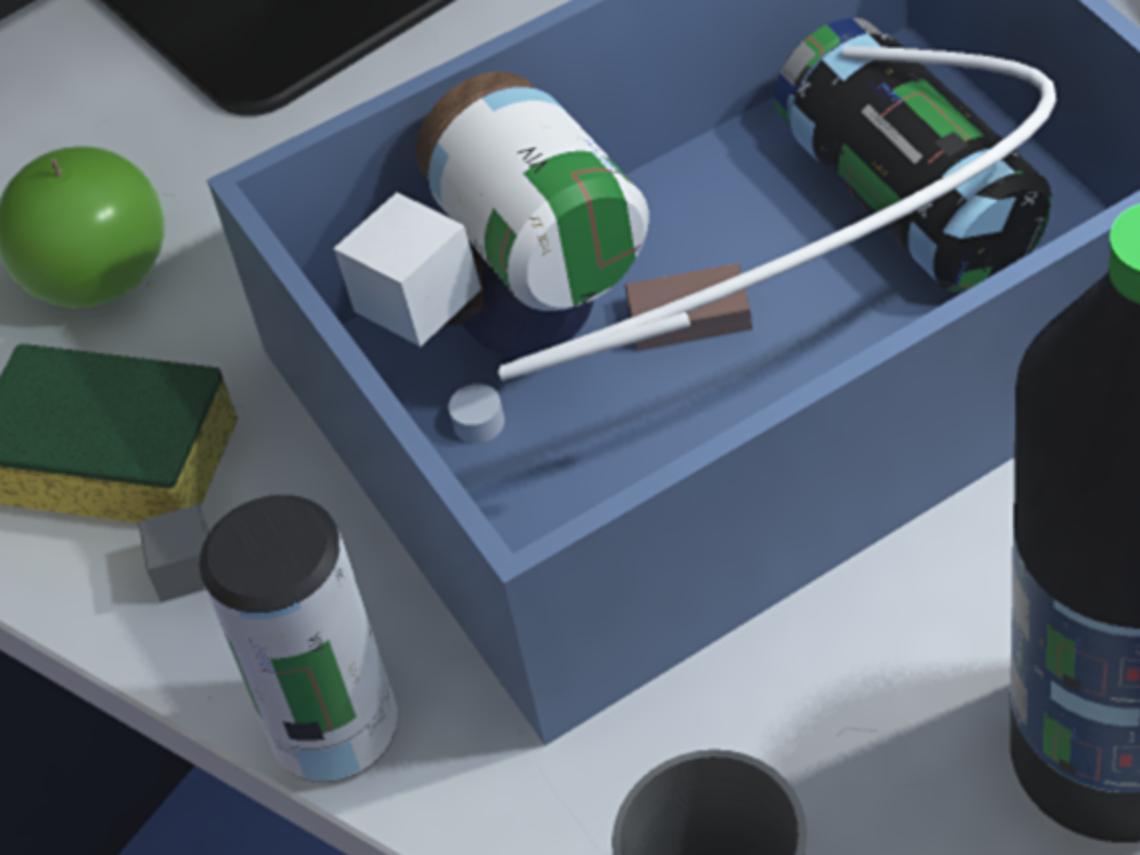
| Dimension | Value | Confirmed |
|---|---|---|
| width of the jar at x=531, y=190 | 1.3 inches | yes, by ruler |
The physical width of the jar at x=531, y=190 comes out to 1.3 inches.
